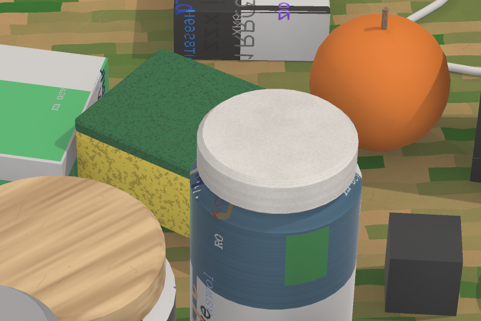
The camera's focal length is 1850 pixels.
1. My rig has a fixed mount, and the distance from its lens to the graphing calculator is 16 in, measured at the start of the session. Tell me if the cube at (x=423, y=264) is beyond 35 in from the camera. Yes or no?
no
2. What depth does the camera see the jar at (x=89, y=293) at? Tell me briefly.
22.7 in.
